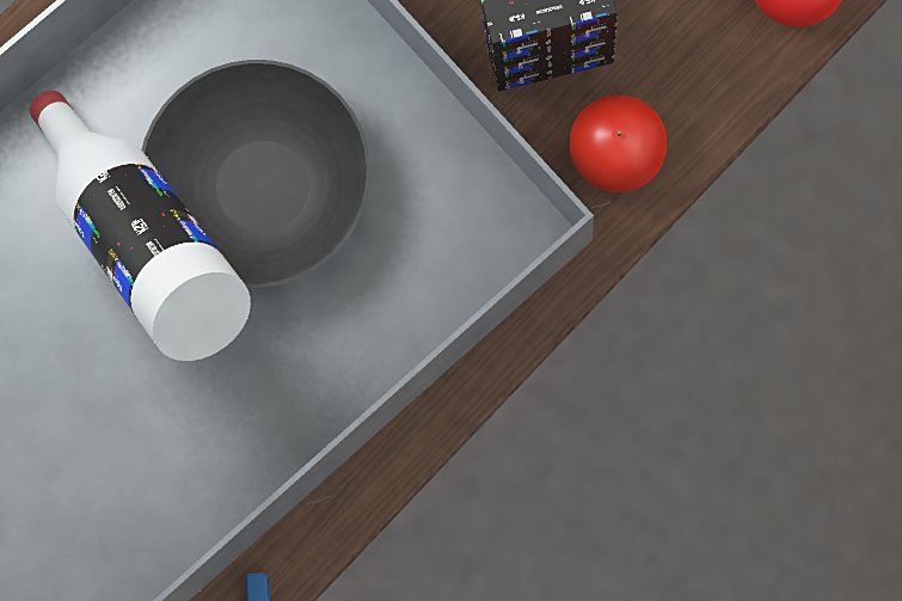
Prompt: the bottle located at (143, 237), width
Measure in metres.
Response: 0.07 metres.

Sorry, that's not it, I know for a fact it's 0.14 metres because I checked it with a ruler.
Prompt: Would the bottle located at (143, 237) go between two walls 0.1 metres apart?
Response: No.

